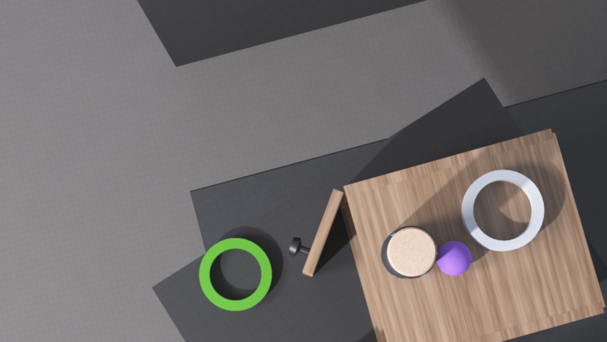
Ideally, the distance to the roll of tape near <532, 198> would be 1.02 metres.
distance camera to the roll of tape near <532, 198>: 2.03 metres
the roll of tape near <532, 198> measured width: 0.1 metres
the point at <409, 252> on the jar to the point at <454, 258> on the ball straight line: 0.11 metres
